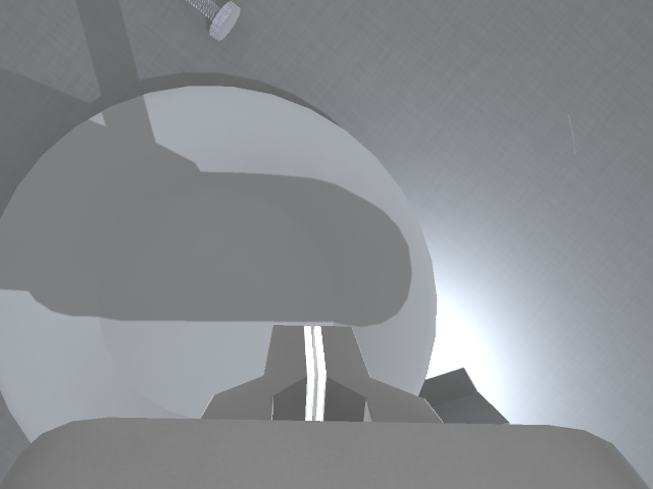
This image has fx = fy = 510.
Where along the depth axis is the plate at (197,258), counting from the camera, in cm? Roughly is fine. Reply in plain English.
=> Estimated at 20 centimetres.
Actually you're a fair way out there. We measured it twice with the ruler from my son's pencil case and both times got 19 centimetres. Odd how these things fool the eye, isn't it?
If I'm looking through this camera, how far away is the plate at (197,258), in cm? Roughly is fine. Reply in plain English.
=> The depth is 19 centimetres.
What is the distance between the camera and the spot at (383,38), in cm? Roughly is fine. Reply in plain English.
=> The depth is 19 centimetres.
